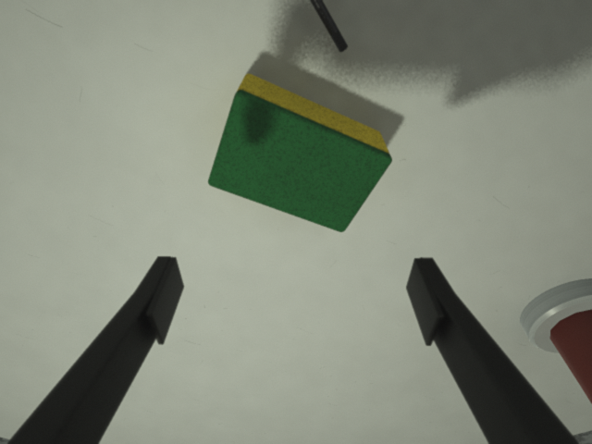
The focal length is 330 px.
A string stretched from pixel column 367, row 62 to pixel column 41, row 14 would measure 18 centimeters.
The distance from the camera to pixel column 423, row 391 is 42.8 centimeters.
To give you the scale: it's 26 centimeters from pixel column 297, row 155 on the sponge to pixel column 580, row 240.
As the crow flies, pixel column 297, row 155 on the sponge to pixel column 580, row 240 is 26 centimeters.
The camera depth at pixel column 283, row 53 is 19.8 centimeters.
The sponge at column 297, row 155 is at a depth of 19.5 centimeters.
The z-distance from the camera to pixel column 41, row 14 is 18.9 centimeters.
